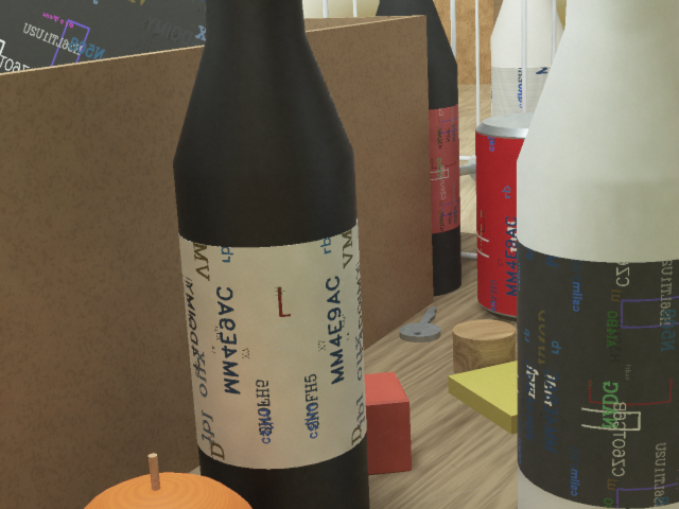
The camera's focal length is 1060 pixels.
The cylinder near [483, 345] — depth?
51 cm
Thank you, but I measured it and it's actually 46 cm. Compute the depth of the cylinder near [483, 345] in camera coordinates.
46 cm
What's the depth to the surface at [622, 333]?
26.7 cm
